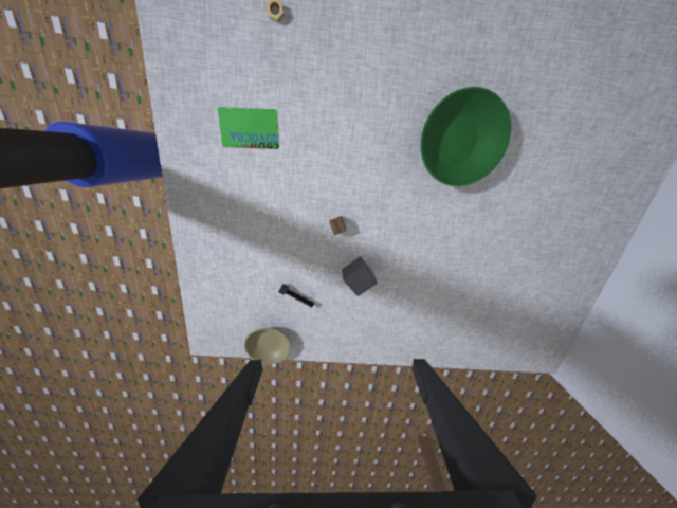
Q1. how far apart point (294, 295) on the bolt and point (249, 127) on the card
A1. Around 0.288 m.

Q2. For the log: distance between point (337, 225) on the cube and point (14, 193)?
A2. Just about 1.755 m.

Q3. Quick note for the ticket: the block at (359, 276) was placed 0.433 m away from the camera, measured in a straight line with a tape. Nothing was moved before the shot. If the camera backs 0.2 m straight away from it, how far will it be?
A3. That comes to 0.633 m.

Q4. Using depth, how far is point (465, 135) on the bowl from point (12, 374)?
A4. I get 2.84 m.

